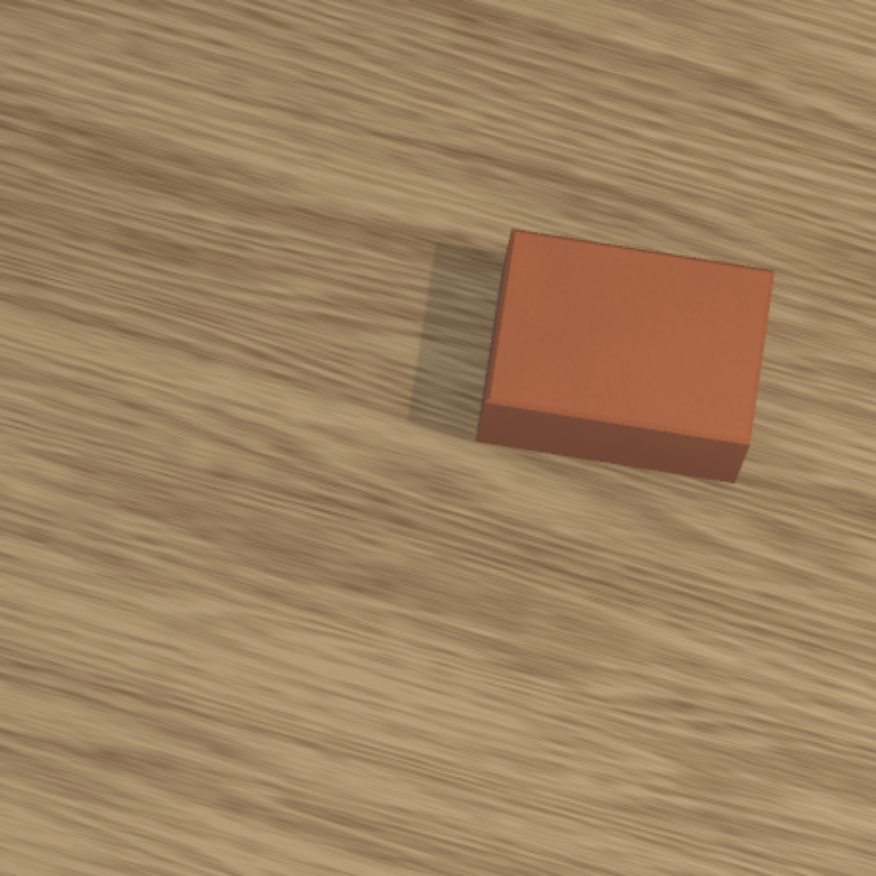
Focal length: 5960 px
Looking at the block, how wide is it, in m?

0.06

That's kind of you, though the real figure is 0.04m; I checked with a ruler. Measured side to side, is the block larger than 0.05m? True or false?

False

